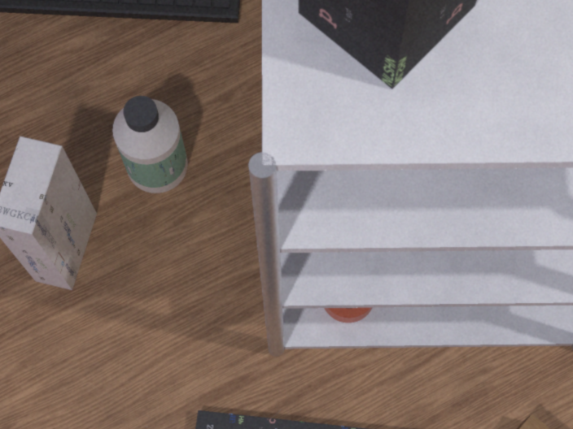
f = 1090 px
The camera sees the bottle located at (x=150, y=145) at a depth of 985 millimeters.
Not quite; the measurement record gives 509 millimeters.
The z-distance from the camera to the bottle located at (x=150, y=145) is 509 millimeters.
